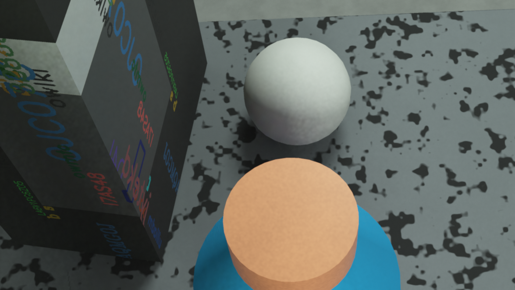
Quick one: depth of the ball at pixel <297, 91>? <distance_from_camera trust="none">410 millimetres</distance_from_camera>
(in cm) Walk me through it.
Physical span ≈ 4.1 cm
Edges: (244, 86), (350, 96)
Span in pixels = √((350 - 244)² + (96 - 86)²) = 106 px
Focal length ≈ 800 px
Distance = focal length × physical span / span in pixels = 800 × 4.1 / 106 = 30.9 cm
